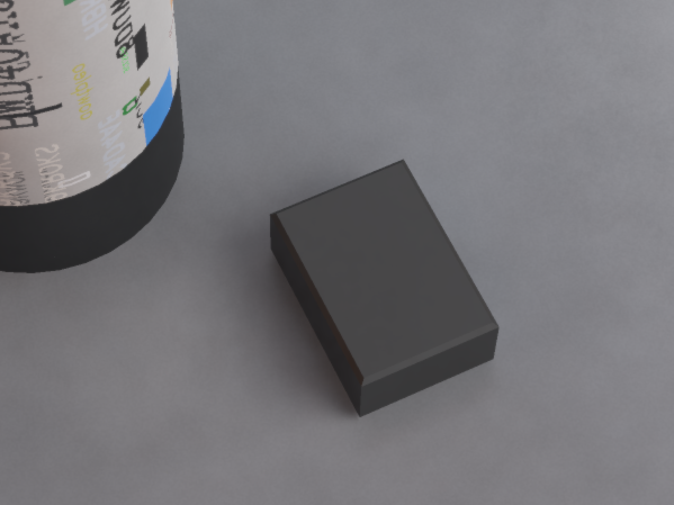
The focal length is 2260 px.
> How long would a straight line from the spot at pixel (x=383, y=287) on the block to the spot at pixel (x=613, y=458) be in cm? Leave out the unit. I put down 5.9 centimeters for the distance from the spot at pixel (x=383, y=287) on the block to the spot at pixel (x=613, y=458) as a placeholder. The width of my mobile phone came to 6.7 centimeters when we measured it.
7.9
